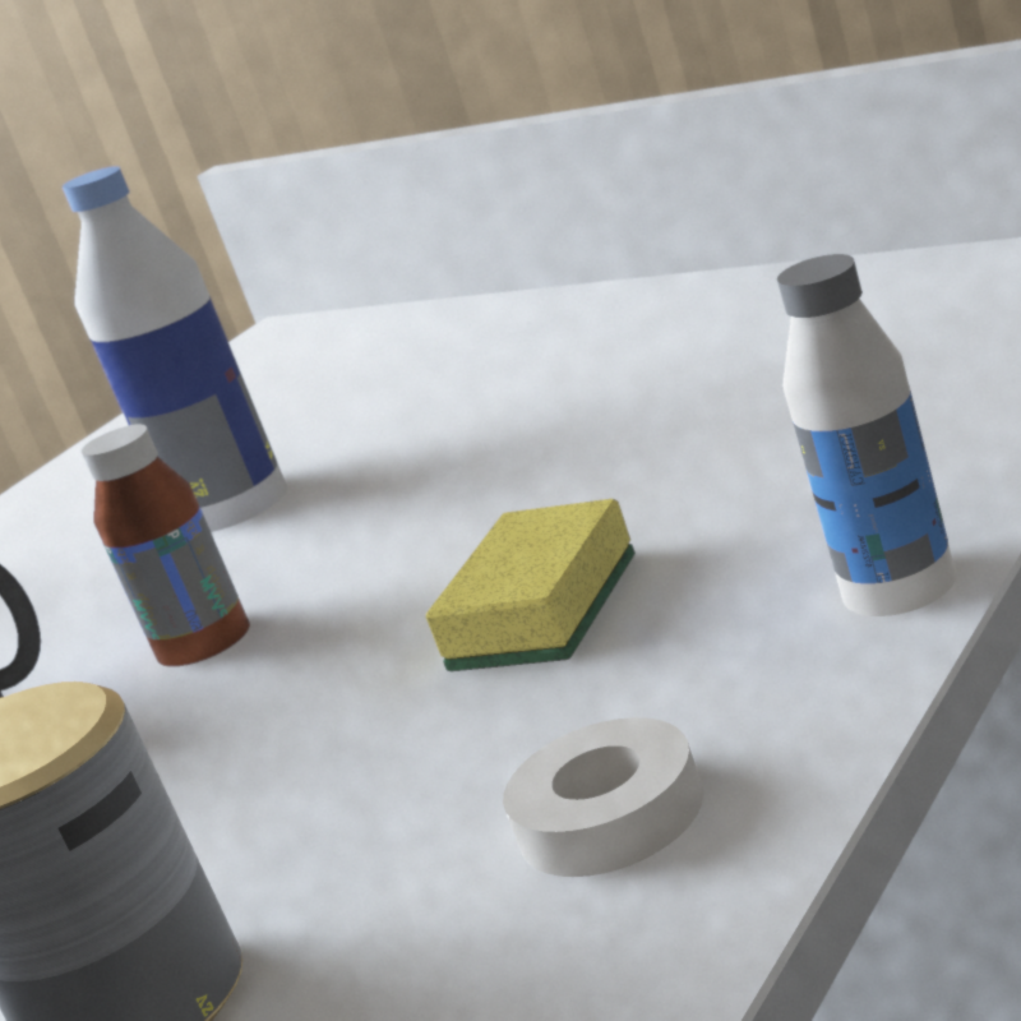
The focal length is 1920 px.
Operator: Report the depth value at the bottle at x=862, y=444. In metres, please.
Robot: 0.724 m
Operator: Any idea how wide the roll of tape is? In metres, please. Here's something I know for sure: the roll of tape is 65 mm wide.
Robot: 0.065 m
